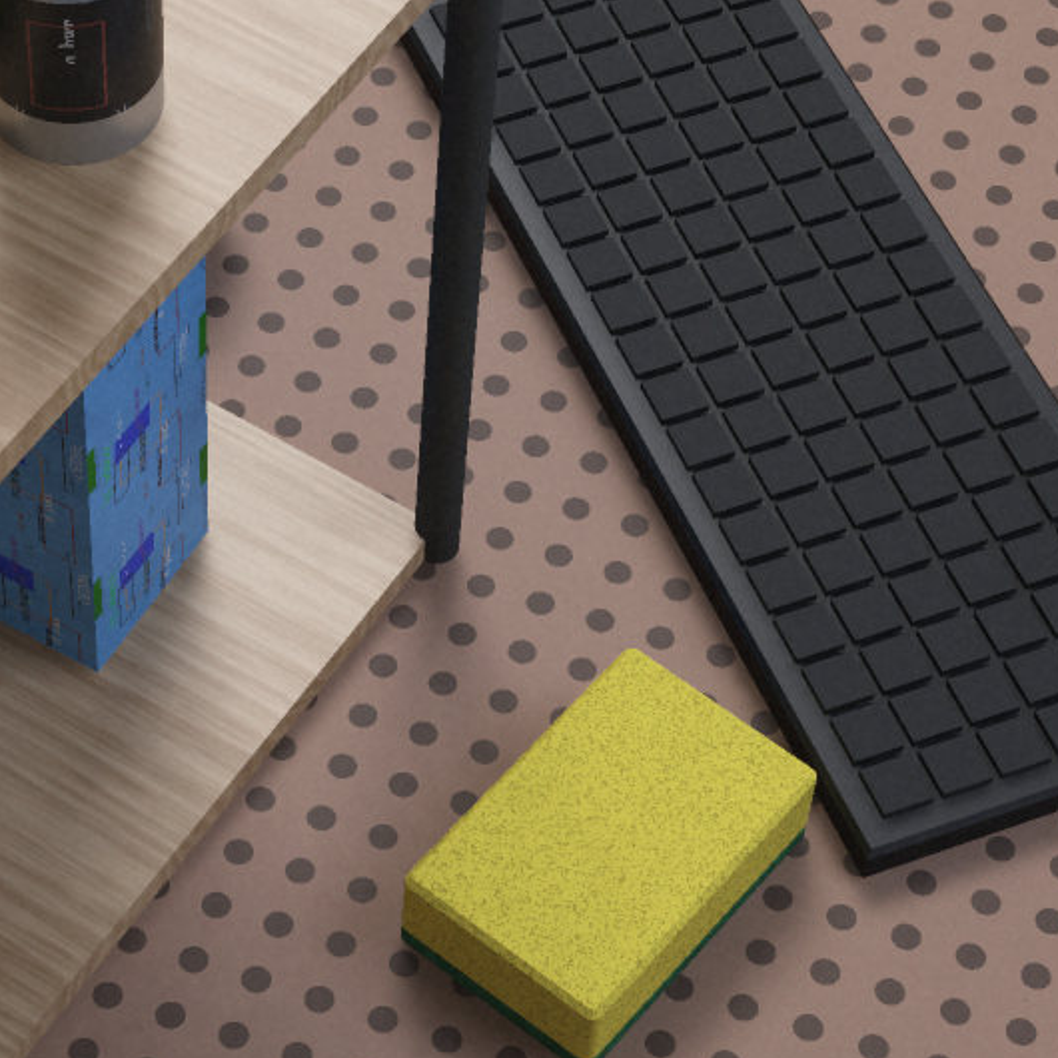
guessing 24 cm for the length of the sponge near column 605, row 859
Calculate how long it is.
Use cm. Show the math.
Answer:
Depth: about 108.3 cm
Endpoints: (478, 995), (732, 715)
Apparent size = sqrt((732 - 478)^2 + (995 - 715)^2) = 378 px
Focal length: about 3840 px
Physical size = depth * apparent size / focal length = 108.3 * 378 / 3840 = 10.7 cm
